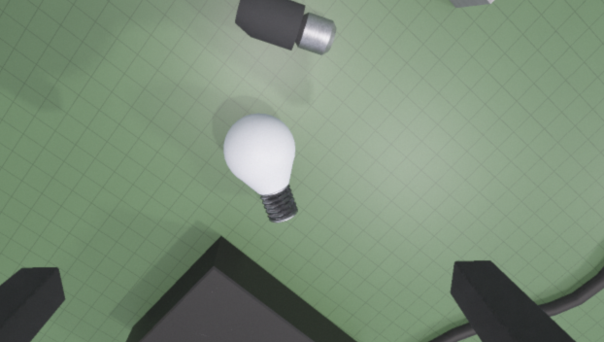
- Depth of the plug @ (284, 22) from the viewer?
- 0.157 m
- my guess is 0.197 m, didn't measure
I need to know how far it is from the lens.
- 0.157 m
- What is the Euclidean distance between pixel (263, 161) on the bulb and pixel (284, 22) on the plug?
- 0.052 m
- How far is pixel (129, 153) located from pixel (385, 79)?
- 0.116 m
